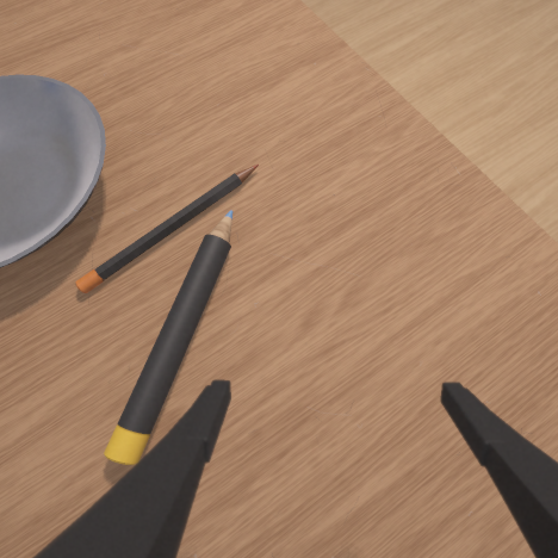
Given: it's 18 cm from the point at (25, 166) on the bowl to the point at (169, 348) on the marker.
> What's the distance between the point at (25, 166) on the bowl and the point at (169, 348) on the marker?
18 cm.
